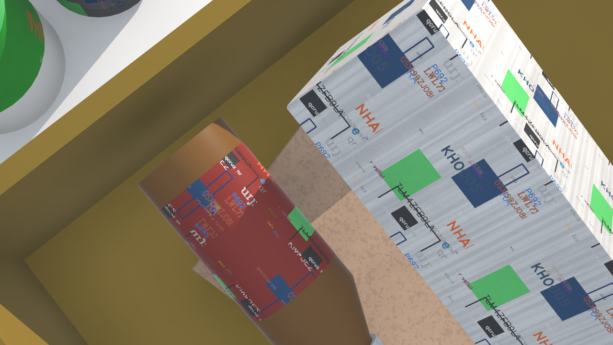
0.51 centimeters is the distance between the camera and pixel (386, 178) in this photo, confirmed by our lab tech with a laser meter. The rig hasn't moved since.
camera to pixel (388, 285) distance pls roughly 44 centimeters
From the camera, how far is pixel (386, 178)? About 34.2 centimeters, going by the photo. Is 0.51 centimeters a typo?
